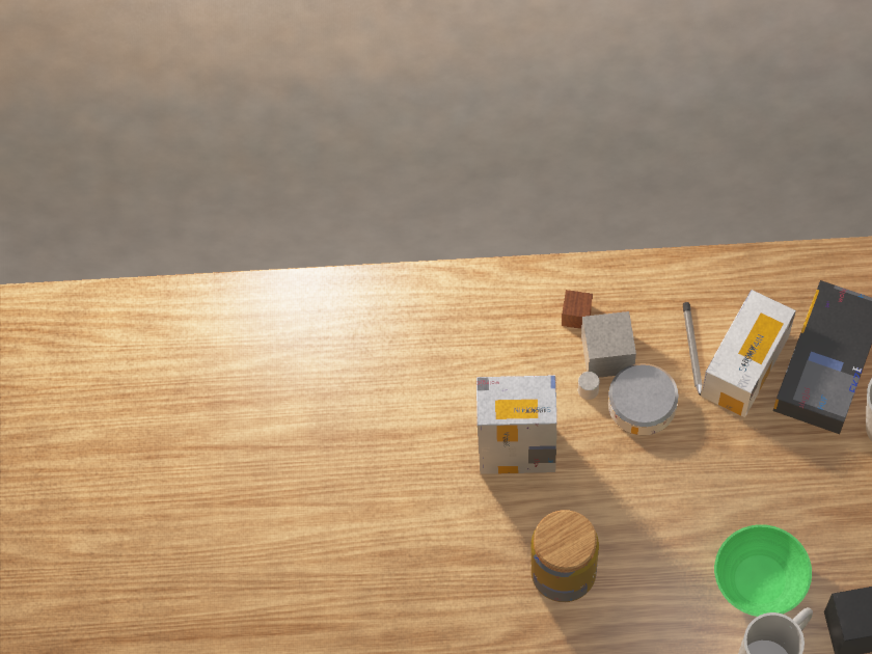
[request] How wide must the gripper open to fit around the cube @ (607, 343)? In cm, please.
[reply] 6
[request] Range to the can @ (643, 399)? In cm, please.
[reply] 244
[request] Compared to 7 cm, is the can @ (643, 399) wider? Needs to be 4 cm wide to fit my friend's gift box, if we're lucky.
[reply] Yes.
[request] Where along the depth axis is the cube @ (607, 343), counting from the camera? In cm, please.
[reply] 245
